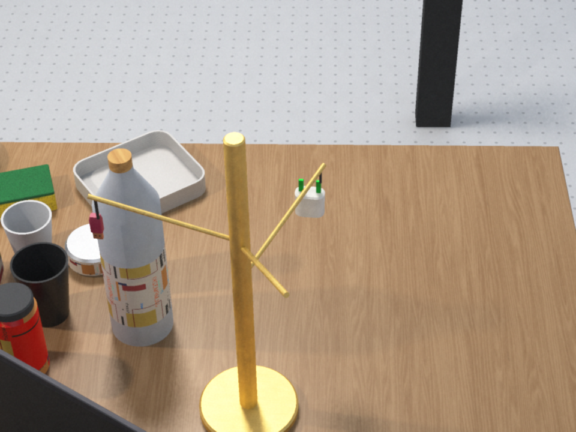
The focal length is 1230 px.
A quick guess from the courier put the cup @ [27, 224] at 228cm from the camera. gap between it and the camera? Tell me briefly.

The depth of the cup @ [27, 224] is 185cm.

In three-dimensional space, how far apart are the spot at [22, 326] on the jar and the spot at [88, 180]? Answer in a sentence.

A string stretched from the spot at [22, 326] on the jar to the spot at [88, 180] would measure 43cm.

